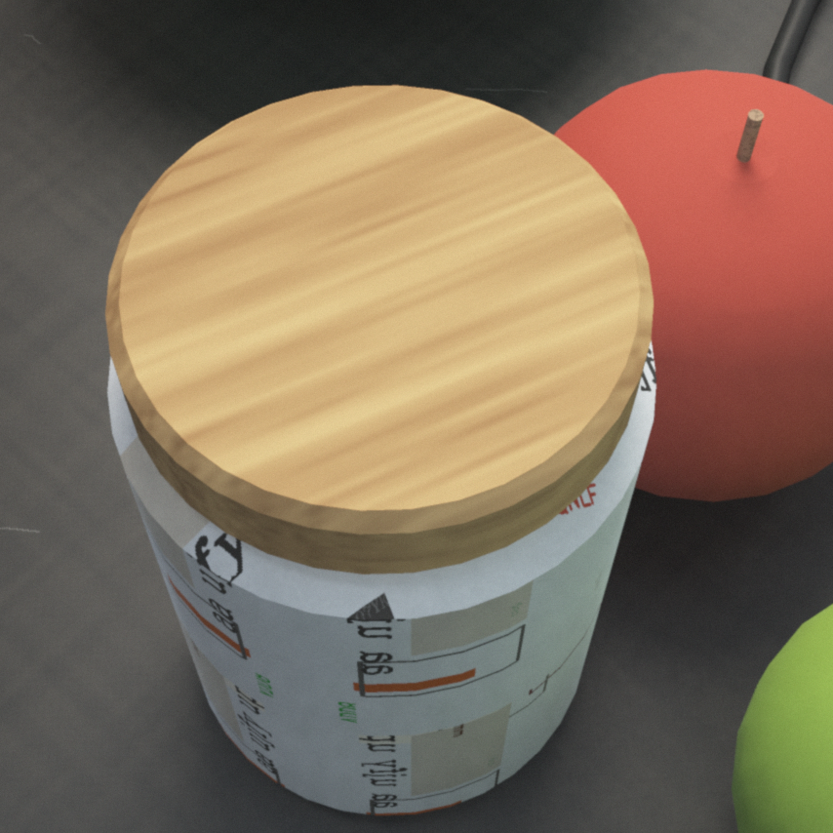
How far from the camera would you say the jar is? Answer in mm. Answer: about 168 mm
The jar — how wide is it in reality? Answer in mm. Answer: about 69 mm
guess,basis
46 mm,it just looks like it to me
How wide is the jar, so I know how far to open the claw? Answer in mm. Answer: about 69 mm
